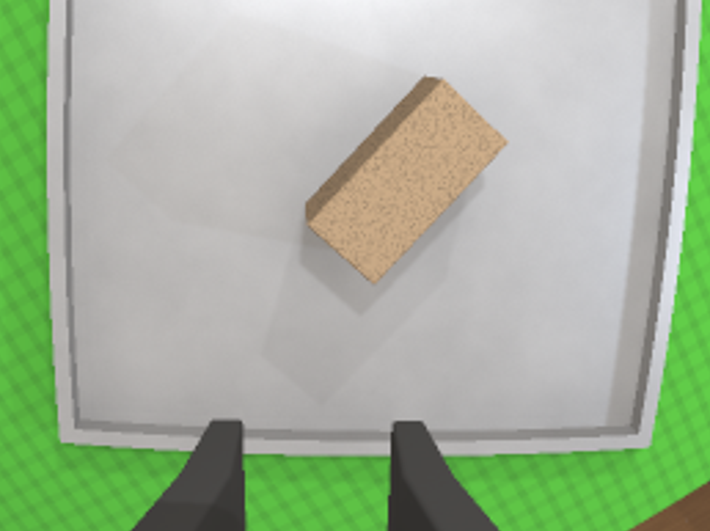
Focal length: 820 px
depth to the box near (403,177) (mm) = 324
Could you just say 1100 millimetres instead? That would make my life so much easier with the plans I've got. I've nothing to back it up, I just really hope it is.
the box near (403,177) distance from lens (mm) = 324
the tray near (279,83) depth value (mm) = 361
